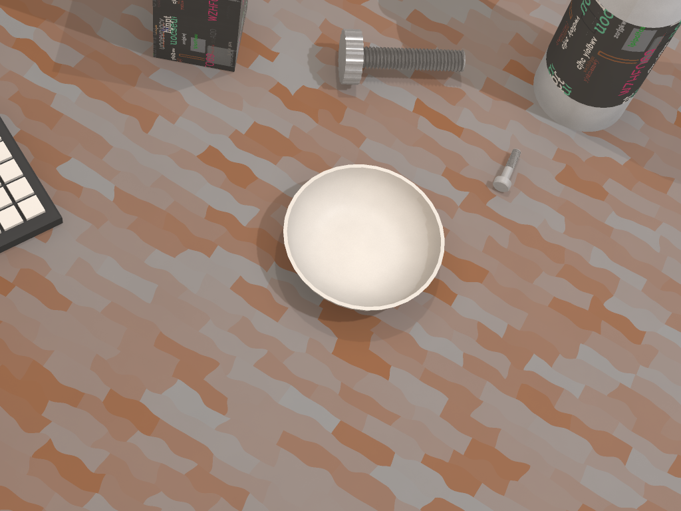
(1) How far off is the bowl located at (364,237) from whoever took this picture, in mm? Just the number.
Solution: 975
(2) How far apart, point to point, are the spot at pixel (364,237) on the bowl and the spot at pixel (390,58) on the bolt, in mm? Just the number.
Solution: 167
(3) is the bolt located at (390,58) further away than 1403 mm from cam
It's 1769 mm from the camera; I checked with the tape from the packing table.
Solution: yes
